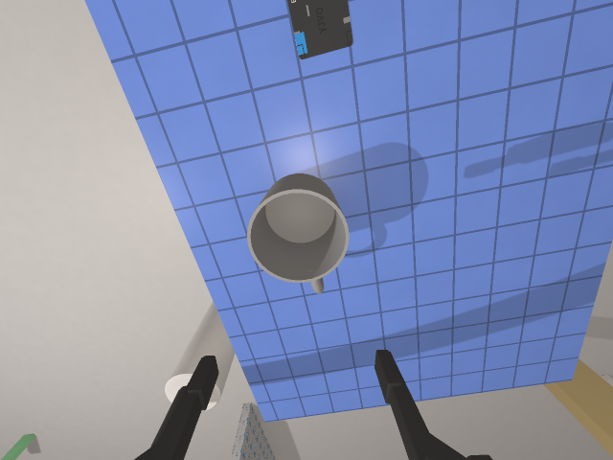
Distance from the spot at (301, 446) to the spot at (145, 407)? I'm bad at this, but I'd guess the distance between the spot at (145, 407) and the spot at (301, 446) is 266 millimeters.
My estimate is 1256 millimeters.

